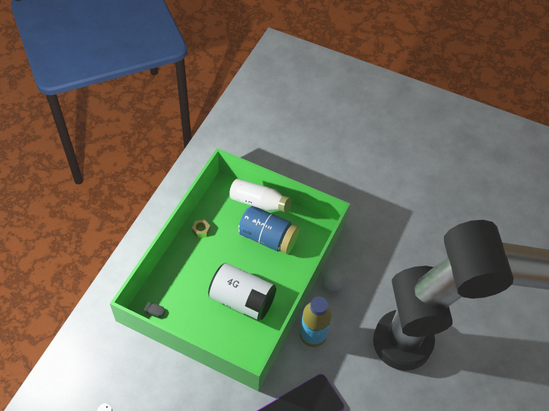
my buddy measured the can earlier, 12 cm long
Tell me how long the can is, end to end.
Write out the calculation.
Real span = 12.0 cm (as stated)
So the length is 12.0 cm.
